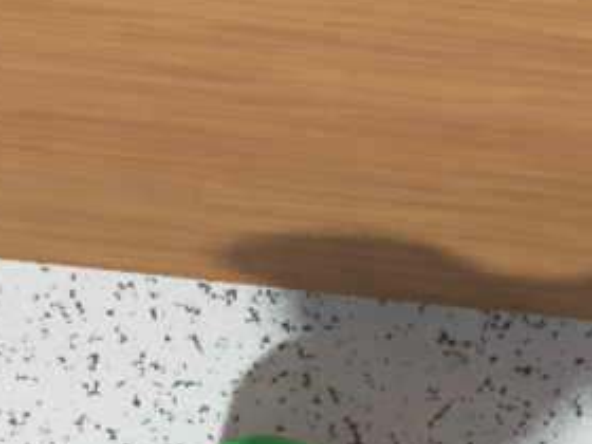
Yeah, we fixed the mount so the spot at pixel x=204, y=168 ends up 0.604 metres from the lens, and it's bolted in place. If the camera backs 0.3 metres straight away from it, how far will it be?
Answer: 0.904 metres.
